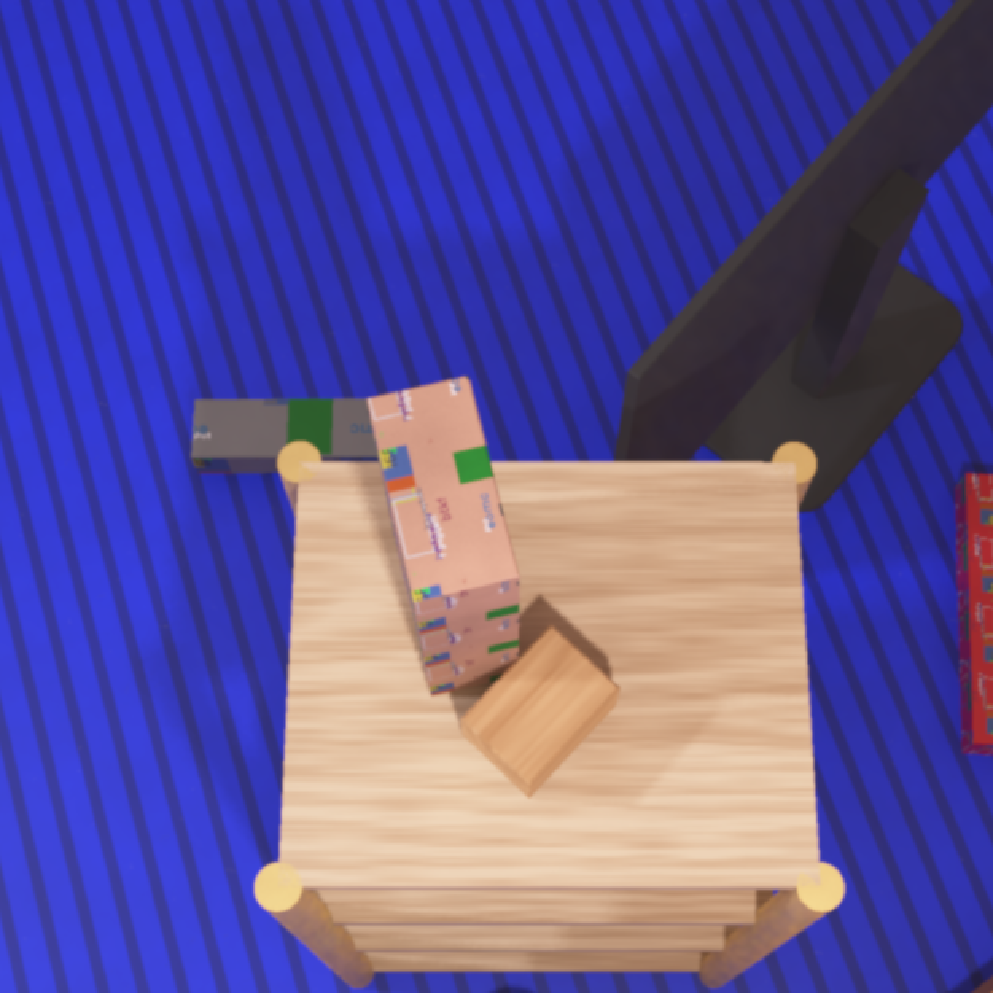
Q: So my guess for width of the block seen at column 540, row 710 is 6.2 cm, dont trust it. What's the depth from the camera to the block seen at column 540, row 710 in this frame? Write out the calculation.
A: Actual size ≈ 4.4 cm
Edge pixels: (503, 677), (577, 745)
Size in pixels = √((577 - 503)² + (745 - 677)²) = 100 px
Focal length ≈ 1870 px
Distance = focal length · actual size / size in pixels = 1870 · 4.4 / 100 = 82.3 cm
